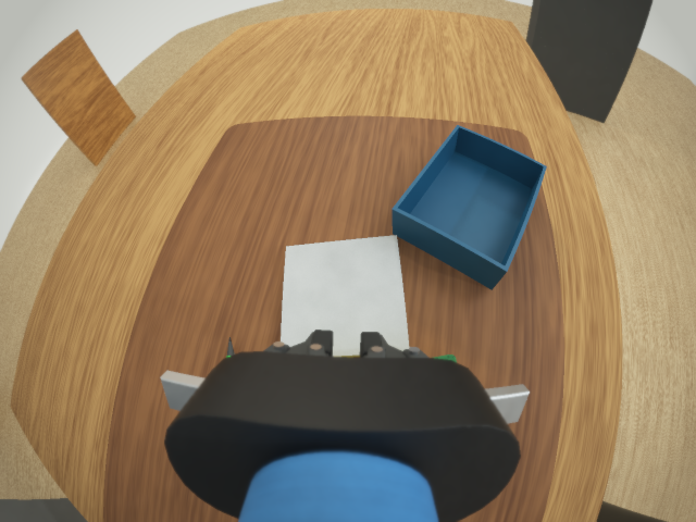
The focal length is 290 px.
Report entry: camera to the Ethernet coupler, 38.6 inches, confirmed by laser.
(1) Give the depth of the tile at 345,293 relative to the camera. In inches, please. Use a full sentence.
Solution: Measured from the camera, the tile at 345,293 is 8.6 inches away.
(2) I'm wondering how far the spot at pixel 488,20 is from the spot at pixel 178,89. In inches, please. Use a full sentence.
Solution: Measured point to point, the spot at pixel 178,89 and the spot at pixel 488,20 are 29.9 inches apart.
